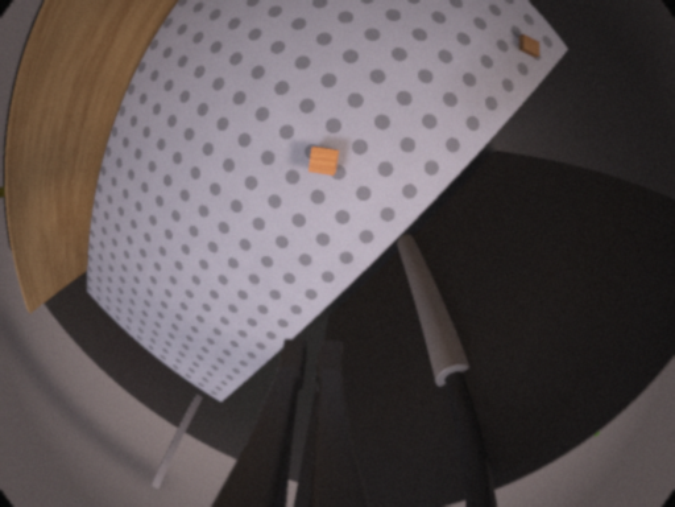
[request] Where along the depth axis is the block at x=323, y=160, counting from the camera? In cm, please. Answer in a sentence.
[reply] The depth of the block at x=323, y=160 is 32.5 centimeters.
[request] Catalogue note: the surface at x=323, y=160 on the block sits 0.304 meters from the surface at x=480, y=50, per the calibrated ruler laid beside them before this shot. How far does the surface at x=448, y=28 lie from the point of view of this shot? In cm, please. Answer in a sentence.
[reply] The camera sees the surface at x=448, y=28 at a depth of 24.8 centimeters.
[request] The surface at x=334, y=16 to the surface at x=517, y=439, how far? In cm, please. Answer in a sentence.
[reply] The direct distance between the surface at x=334, y=16 and the surface at x=517, y=439 works out to 73.3 centimeters.
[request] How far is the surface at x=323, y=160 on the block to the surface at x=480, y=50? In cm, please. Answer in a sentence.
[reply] The surface at x=323, y=160 on the block and the surface at x=480, y=50 are 30.4 centimeters apart.
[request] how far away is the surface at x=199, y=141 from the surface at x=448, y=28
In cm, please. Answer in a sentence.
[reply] The straight-line distance between the surface at x=448, y=28 and the surface at x=199, y=141 is 43.4 centimeters.
